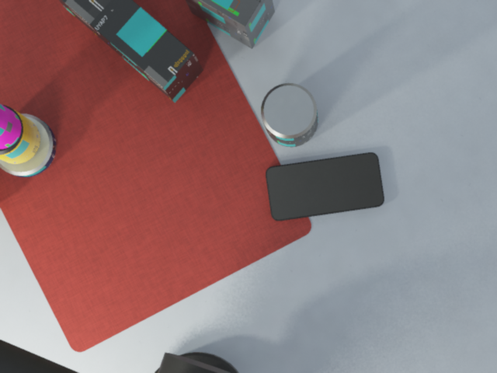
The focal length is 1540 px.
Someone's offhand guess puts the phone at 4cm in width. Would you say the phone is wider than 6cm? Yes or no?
yes
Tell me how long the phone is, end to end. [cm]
~16cm
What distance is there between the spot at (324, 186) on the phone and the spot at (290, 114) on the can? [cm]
~14cm
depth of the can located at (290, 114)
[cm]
~203cm
